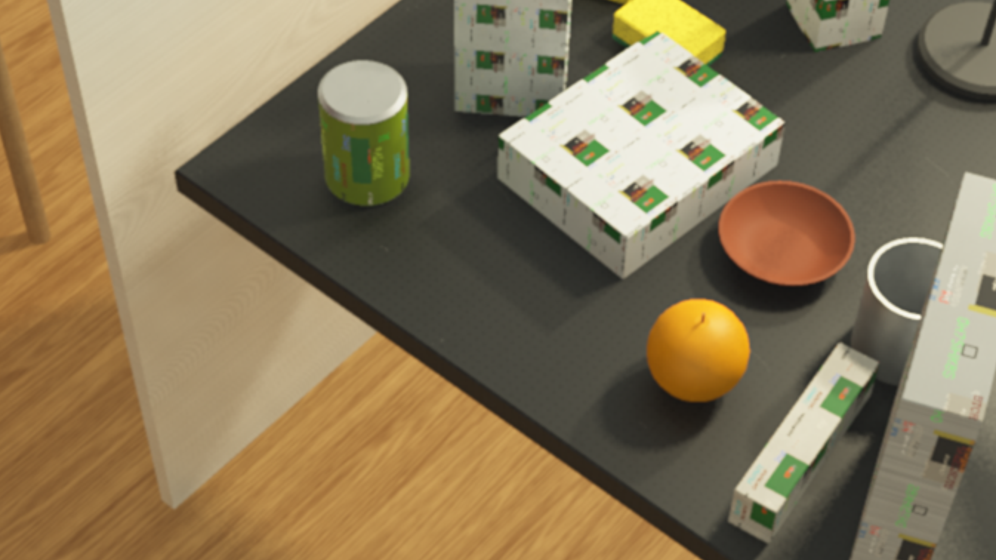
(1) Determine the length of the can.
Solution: ~0.4 ft
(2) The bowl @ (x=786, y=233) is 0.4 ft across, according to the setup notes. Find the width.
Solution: 0.4 ft
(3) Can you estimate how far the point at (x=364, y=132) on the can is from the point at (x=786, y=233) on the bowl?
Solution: ~1.3 ft
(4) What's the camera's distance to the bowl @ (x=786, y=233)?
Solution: ~5.9 ft
